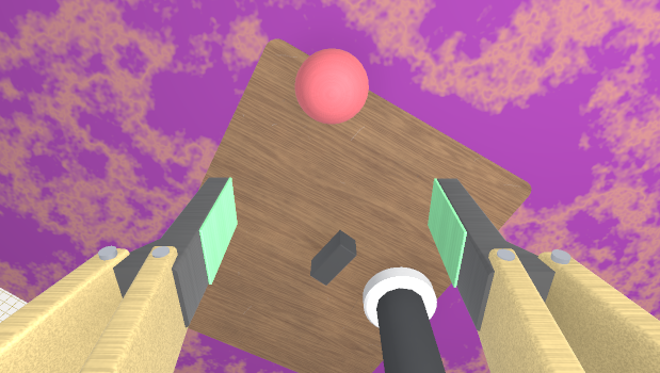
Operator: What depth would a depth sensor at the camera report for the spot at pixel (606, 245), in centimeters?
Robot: 44
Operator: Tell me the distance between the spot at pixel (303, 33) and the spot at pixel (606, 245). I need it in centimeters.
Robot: 42.4
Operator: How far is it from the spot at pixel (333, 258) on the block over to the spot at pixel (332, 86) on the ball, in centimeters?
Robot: 20
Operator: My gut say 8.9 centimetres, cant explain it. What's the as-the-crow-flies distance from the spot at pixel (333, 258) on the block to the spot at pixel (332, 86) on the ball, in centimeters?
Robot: 20
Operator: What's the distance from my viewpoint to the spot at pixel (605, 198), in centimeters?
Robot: 41.3
